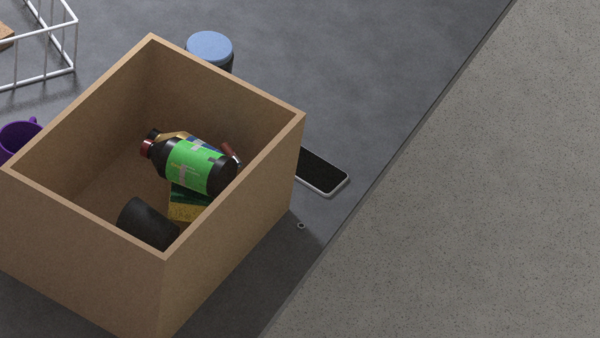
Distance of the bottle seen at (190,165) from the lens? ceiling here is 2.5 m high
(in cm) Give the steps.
Real size ~ 6.7 cm
Opposite edges: (179, 184), (195, 144)
Size in pixels = sqrt((195 - 179)**2 + (184 - 144)**2) = 43 px
Focal length ~ 1990 px
Depth = focal length * real size / size in pixels = 1990 * 6.7 / 43 = 310.1 cm
